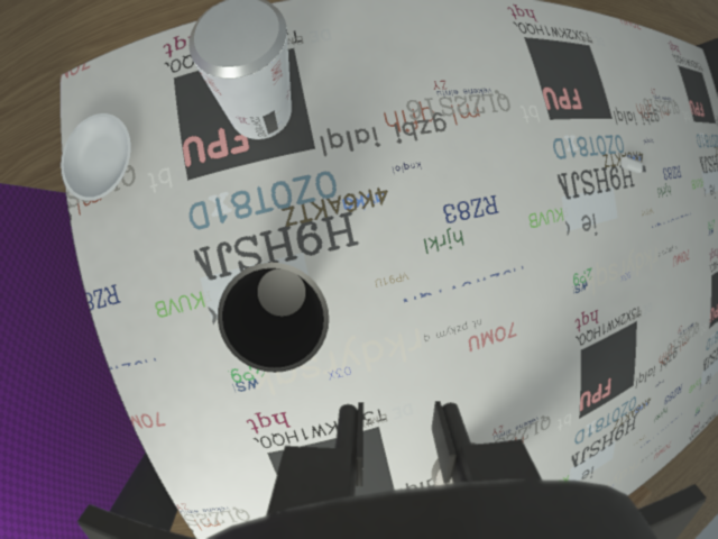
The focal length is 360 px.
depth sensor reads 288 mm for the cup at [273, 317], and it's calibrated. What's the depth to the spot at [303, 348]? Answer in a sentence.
The depth is 219 mm.

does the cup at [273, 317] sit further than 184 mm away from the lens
Yes.

